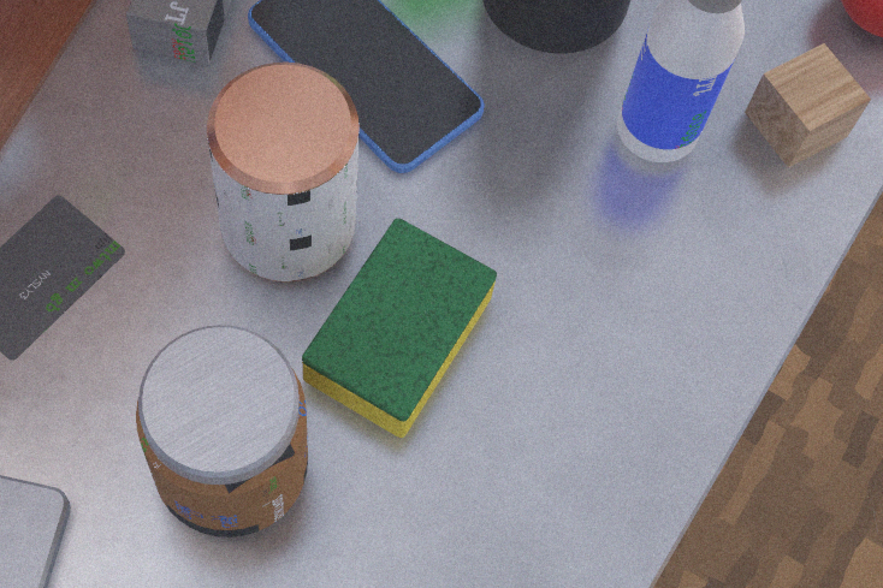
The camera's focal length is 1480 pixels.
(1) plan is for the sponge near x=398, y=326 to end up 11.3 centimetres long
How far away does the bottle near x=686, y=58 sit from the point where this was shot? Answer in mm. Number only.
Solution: 736
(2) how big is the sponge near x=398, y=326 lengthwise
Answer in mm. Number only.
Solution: 99
